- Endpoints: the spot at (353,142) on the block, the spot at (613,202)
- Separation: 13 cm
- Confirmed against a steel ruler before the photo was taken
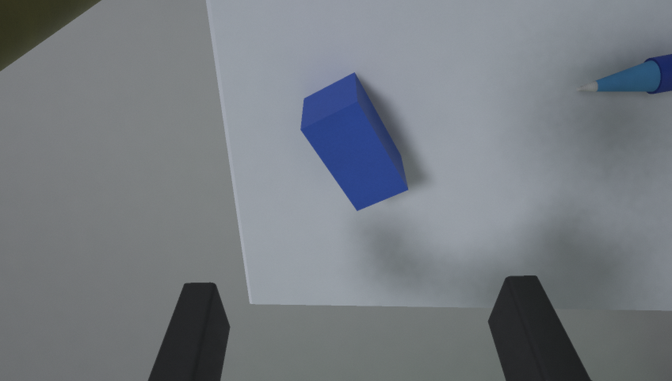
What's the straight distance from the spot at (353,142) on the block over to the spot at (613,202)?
The answer is 13 cm.
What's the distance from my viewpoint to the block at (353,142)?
That's 15 cm.
